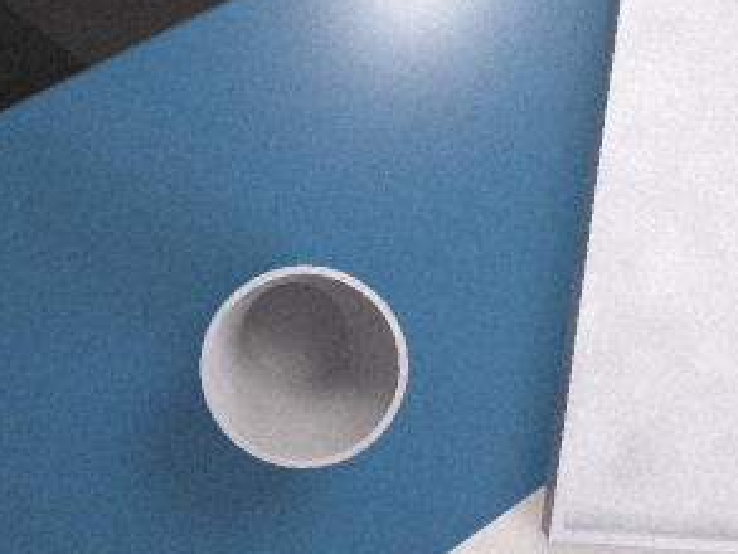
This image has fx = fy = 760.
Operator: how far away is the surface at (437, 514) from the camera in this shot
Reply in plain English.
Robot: The surface at (437, 514) sits about 385 mm away.
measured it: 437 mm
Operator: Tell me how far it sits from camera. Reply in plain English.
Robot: 437 mm, going by the figure you gave.
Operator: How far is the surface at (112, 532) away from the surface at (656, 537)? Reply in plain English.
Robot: It comes to 300 mm.
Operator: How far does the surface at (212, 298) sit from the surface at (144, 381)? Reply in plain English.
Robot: It comes to 60 mm.
